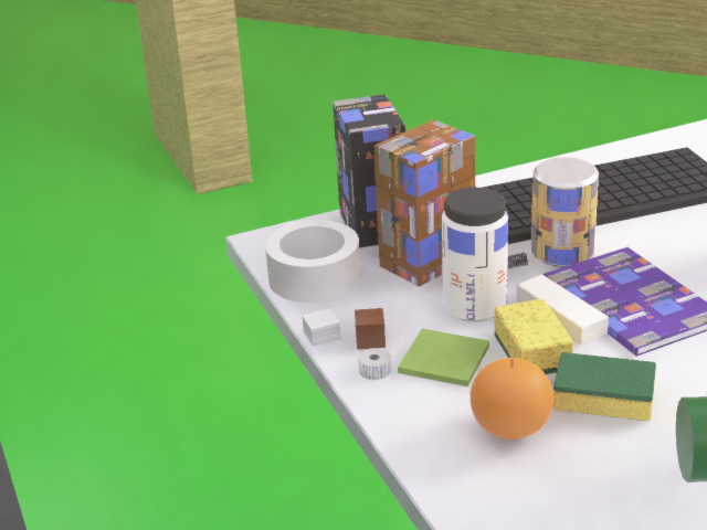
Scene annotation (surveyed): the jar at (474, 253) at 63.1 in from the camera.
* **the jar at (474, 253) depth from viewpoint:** 63.1 in.
